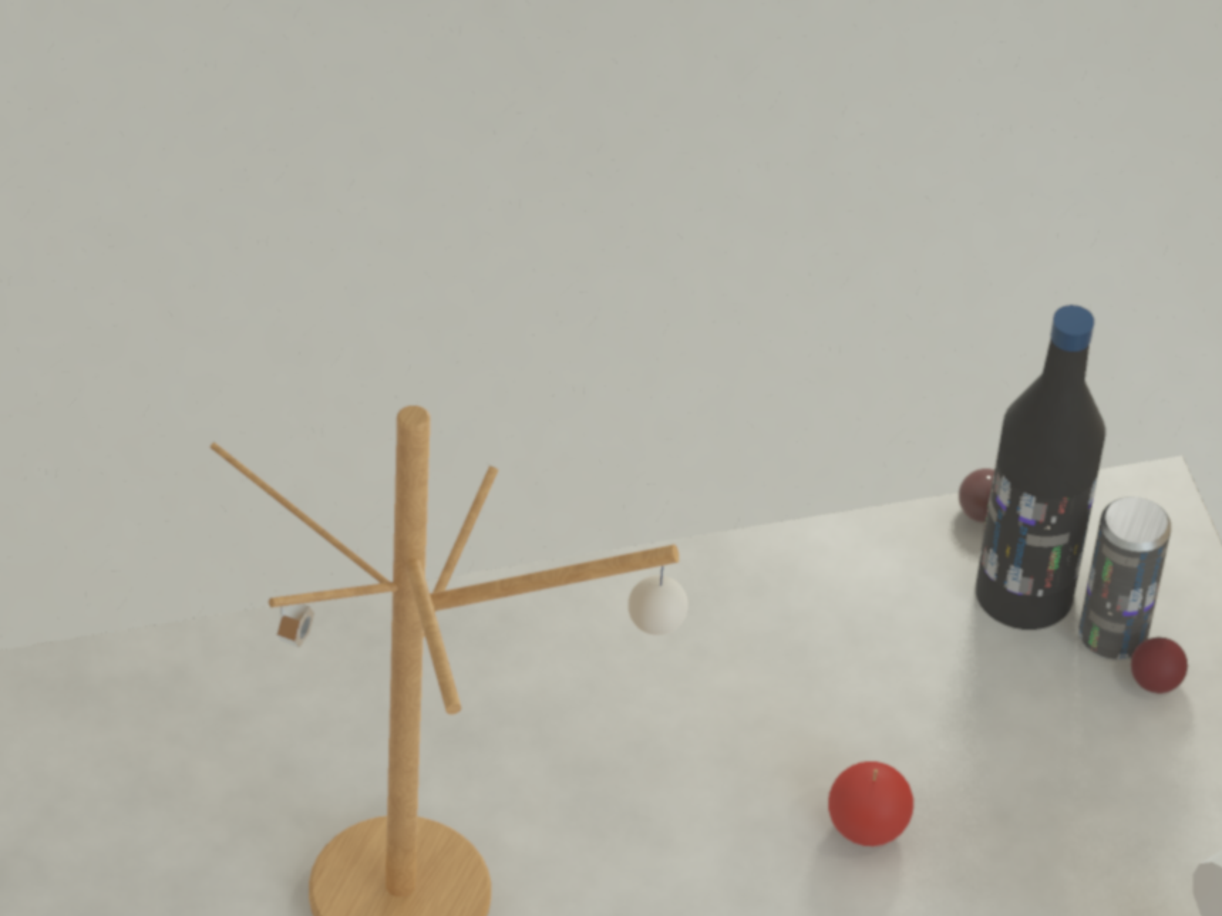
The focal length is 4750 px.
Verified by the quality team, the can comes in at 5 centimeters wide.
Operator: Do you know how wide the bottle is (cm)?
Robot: Roughly 7 centimeters.
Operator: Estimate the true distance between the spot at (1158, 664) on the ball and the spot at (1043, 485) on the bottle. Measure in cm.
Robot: Roughly 17 centimeters.
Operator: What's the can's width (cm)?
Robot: 5 centimeters.
